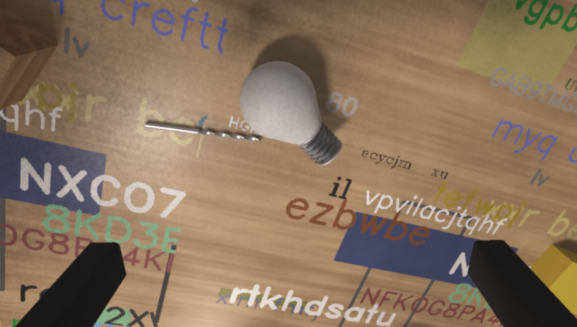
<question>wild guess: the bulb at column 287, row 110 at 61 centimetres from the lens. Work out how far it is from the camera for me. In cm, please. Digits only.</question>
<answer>15</answer>
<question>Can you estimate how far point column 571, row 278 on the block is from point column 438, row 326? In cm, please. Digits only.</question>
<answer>9.5</answer>
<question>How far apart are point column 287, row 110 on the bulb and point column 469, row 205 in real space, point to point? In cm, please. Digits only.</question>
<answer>14.6</answer>
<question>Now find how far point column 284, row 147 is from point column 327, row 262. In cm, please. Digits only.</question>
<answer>8.7</answer>
